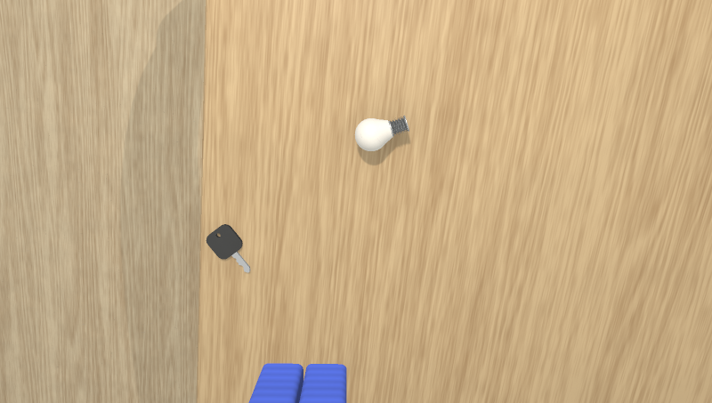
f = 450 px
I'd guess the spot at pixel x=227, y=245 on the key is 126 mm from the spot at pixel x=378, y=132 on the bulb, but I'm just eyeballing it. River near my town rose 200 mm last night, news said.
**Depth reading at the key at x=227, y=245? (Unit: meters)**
0.405 metres

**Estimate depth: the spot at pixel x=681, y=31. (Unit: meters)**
0.349 metres

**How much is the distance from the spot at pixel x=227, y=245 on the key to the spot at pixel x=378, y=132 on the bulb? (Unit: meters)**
0.172 metres

